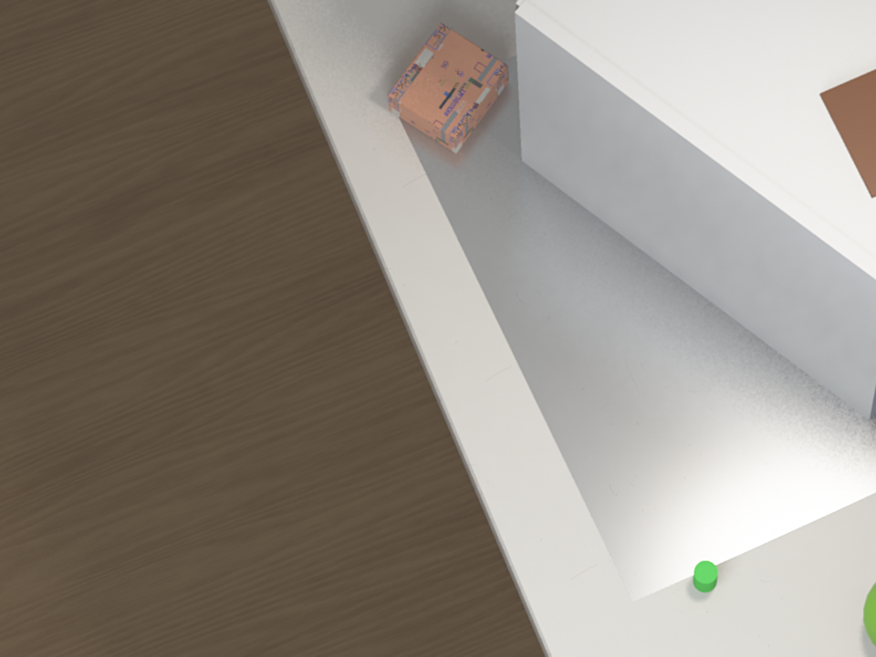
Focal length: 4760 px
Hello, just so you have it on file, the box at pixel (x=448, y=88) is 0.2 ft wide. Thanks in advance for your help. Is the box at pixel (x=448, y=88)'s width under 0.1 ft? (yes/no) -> no
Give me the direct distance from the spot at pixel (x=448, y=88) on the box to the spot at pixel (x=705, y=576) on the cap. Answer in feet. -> 1.3
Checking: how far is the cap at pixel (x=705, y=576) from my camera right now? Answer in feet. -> 10.3
